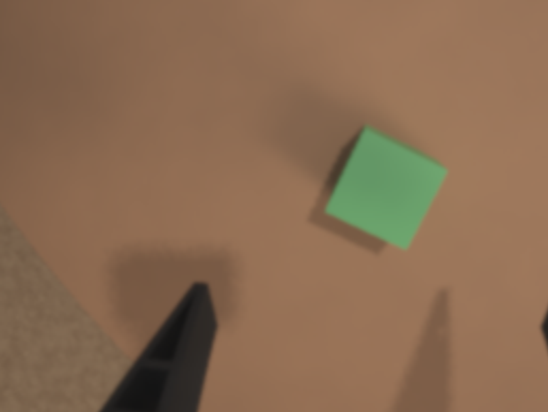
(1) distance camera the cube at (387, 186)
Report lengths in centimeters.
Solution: About 16.5 cm
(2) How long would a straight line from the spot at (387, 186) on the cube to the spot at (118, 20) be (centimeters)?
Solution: About 13.6 cm
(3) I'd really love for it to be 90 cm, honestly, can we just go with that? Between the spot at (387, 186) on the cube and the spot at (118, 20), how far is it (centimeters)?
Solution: About 13.6 cm
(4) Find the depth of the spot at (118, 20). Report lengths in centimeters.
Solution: About 20.2 cm
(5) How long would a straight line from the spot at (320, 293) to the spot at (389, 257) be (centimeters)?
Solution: About 3.4 cm
